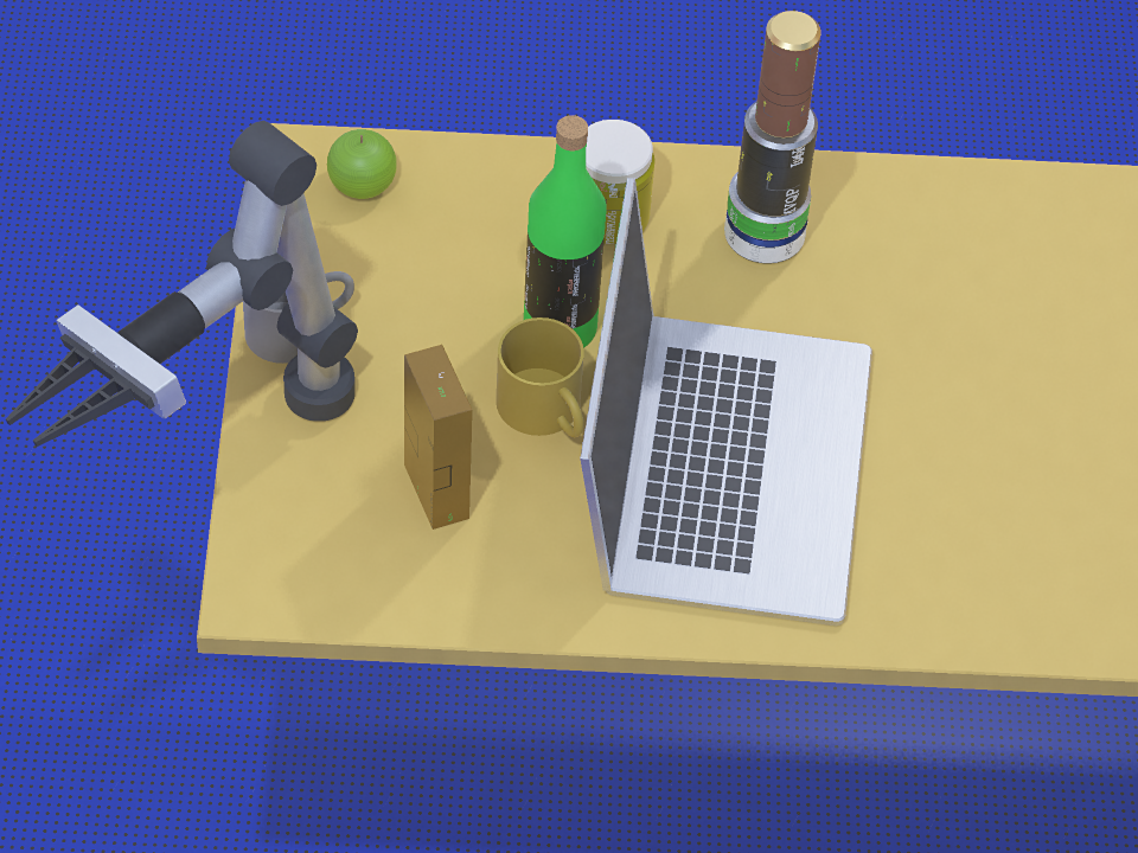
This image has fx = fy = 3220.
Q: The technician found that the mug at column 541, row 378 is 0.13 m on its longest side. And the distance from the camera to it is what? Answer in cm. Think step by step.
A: Real size ≈ 13.0 cm (given)
Opposite edges: (539, 434), (540, 317)
Size in pixels = √((540 - 539)² + (434 - 317)²) = 117 px
Distance = focal length · real size / size in pixels = 3220 · 13.0 / 117 = 357.8 cm
